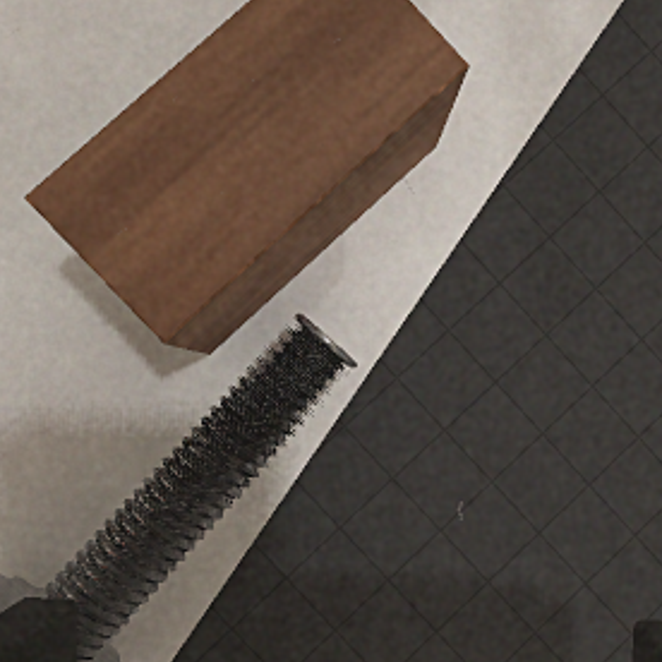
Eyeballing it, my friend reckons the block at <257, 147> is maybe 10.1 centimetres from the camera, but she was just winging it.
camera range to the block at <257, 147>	16.7 centimetres
